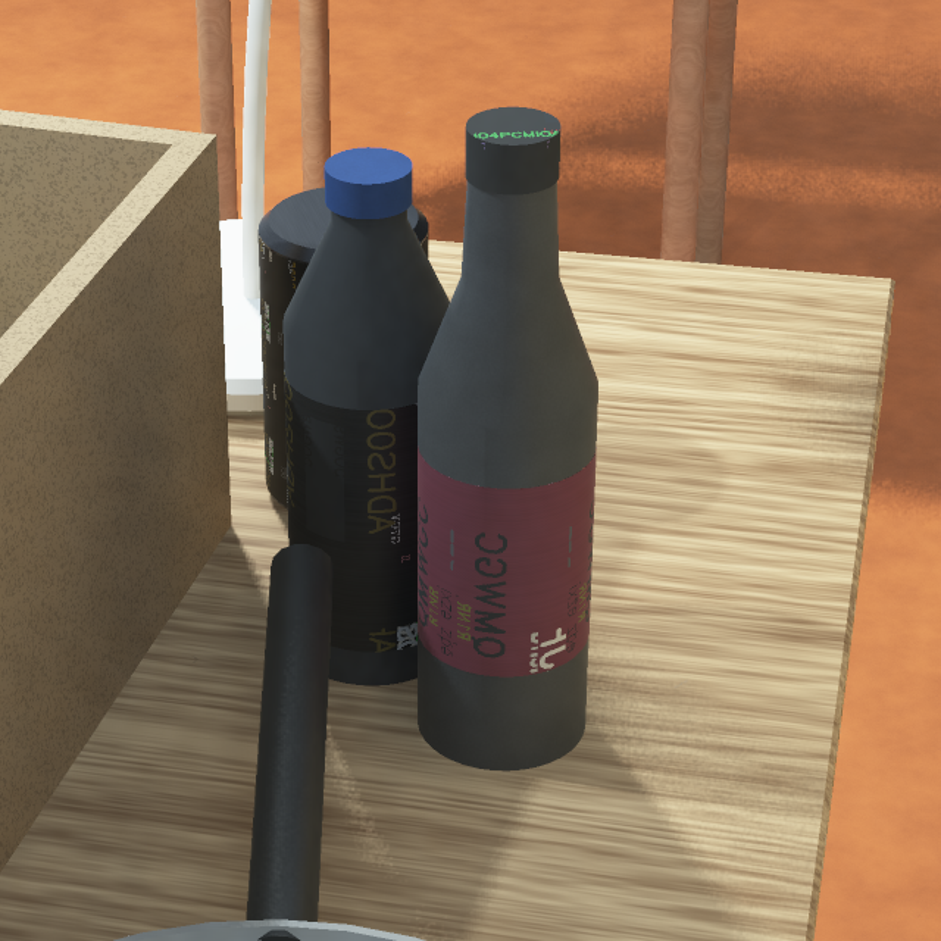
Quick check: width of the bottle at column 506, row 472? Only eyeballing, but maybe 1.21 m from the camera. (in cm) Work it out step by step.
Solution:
Distance ≈ 92.8 cm
Opposite edges: (418, 438), (596, 438)
Size in pixels = 596 - 418 = 178 px
Focal length ≈ 2800 px
Actual size = distance · size in pixels / focal length = 92.8 · 178 / 2800 = 5.9 cm
